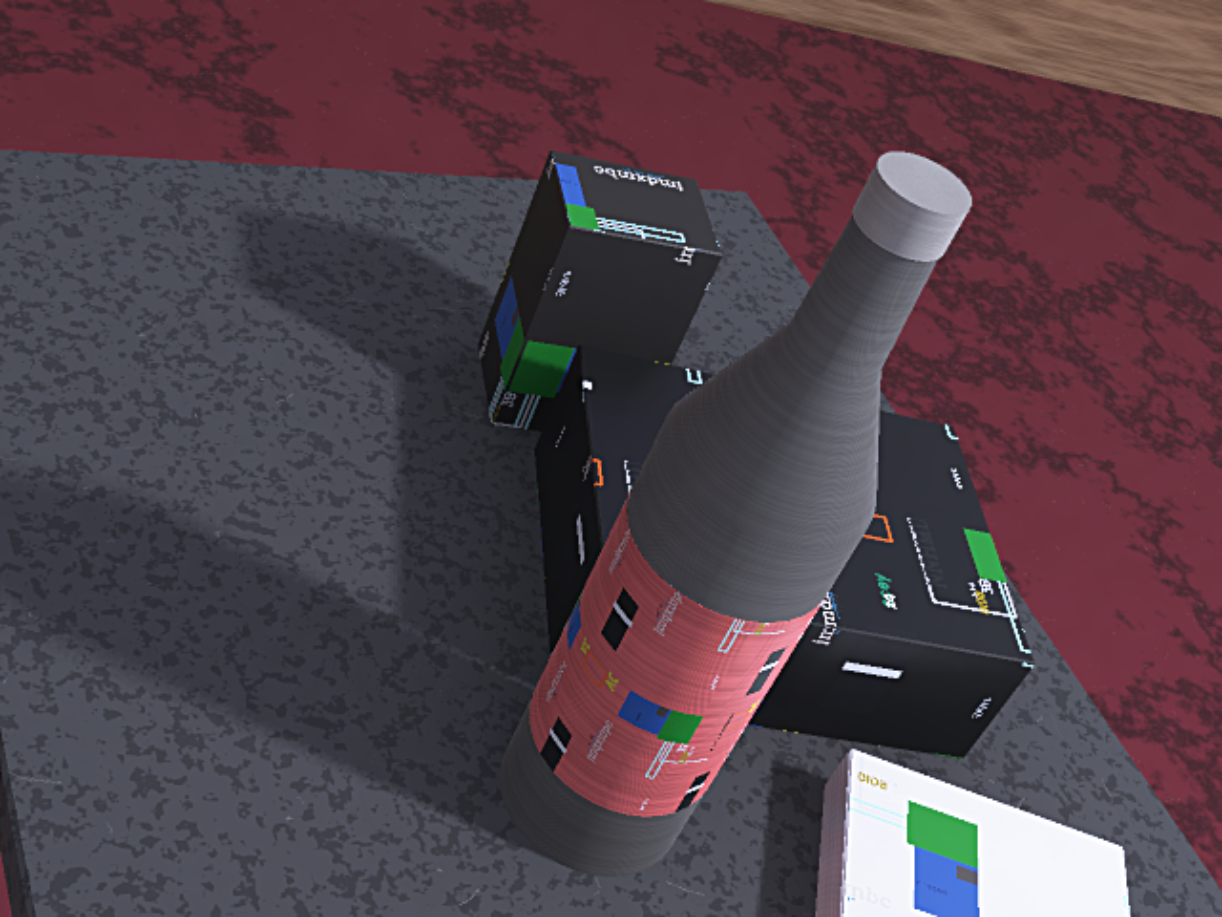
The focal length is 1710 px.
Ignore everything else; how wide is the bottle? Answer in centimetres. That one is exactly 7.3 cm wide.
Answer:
7.3 cm
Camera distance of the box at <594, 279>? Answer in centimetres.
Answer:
78.4 cm
